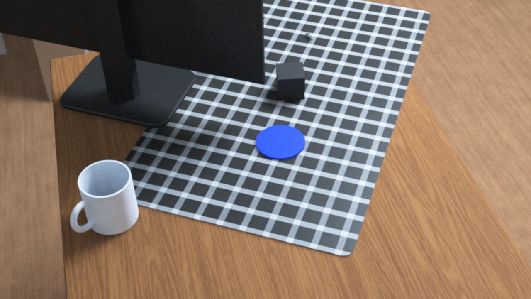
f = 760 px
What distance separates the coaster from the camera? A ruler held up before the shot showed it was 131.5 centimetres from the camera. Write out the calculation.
Depth ≈ 131.5 cm (given)
There's nothing to calculate: the depth is 131.5 cm.
